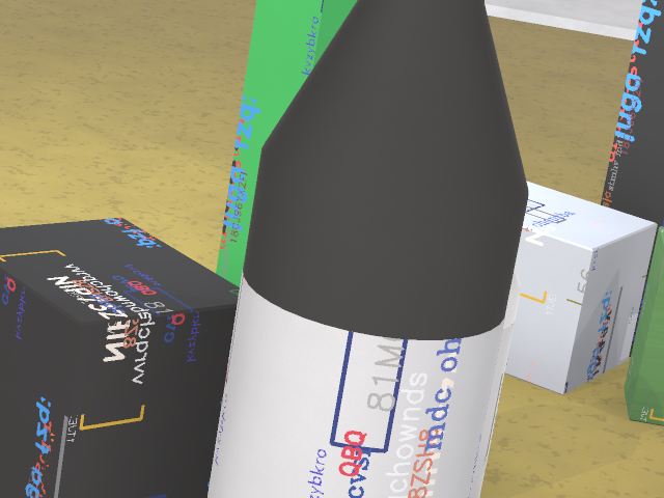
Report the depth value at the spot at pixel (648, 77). 39.7 in
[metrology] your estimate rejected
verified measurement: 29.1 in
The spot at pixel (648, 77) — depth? 29.1 in
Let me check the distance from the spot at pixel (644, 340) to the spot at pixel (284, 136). 11.6 in
